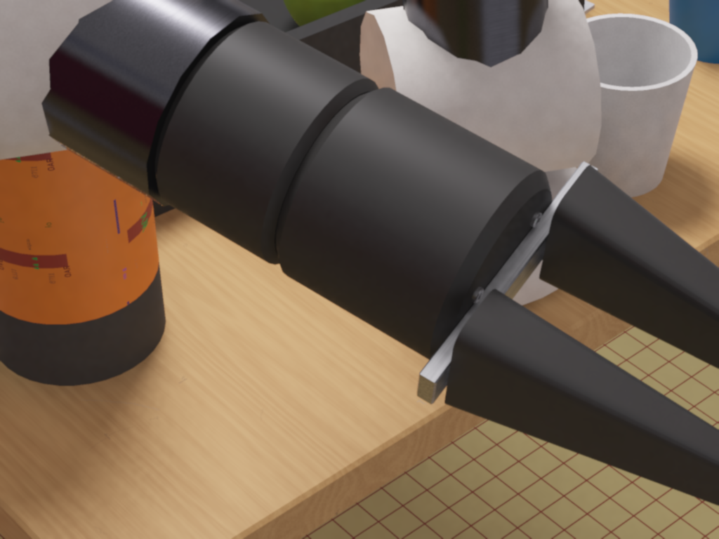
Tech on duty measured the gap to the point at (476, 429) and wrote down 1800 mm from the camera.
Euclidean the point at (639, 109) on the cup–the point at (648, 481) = 890 mm.
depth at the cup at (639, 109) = 907 mm.
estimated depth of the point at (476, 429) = 1800 mm.
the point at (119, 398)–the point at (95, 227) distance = 89 mm.
